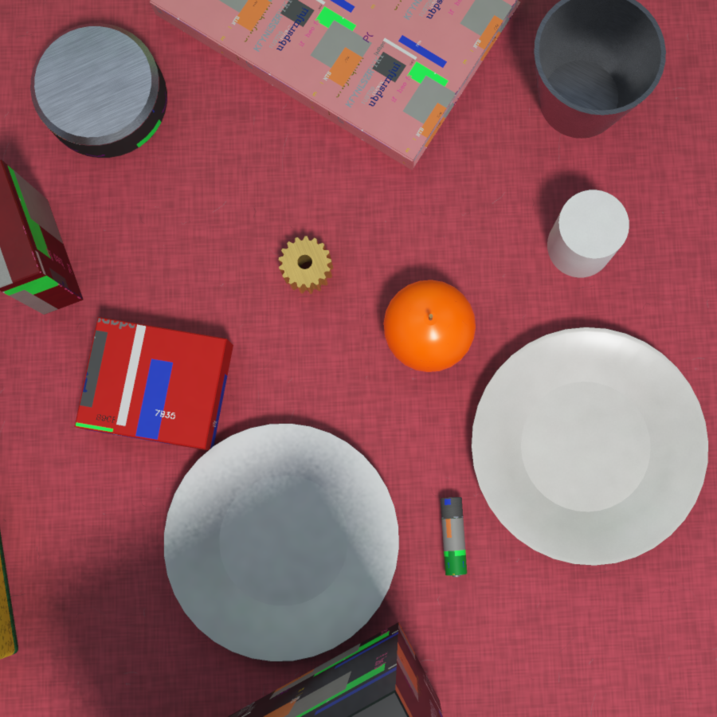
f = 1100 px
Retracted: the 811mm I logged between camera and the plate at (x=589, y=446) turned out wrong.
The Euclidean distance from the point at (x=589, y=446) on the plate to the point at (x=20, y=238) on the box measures 382mm.
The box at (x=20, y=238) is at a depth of 657mm.
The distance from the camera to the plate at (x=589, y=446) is 731mm.
